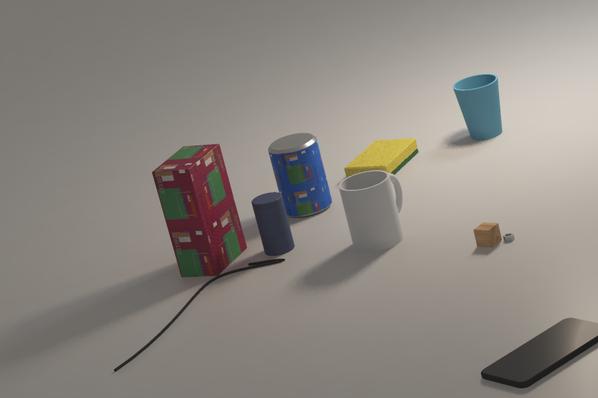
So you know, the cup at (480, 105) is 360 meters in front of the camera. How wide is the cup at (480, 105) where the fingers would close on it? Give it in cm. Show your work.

360 meters can't be right, so I'll go by the picture.
Distance: about 331.2 cm
Opposite edges: (462, 113), (499, 101)
Span in the image = sqrt((499 - 462)^2 + (113 - 101)^2) = 39 px
Focal length: about 2150 px
Actual span = distance * span in the image / focal length = 331.2 * 39 / 2150 = 6.0 cm
